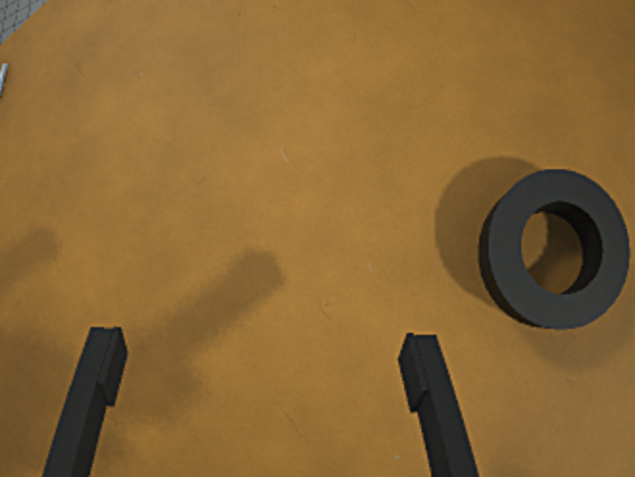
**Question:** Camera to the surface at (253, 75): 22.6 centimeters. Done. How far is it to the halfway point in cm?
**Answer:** 11.3 centimeters.

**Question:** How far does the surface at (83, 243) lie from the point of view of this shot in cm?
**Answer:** 22.6 centimeters.

